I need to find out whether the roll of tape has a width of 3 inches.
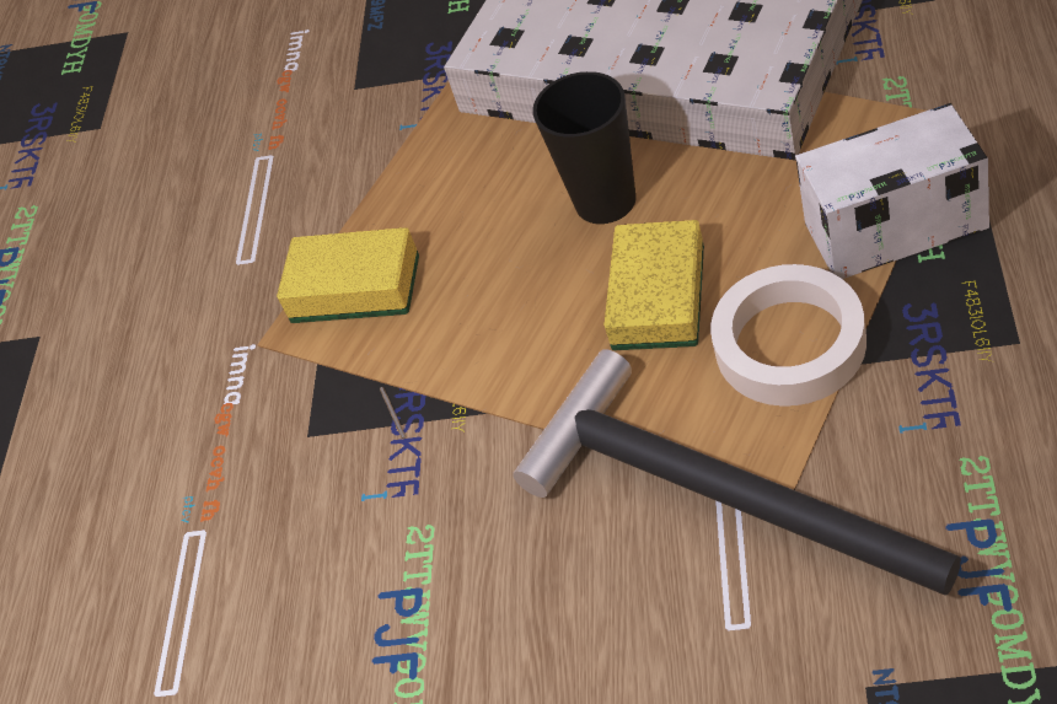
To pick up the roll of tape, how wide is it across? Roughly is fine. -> 4 inches
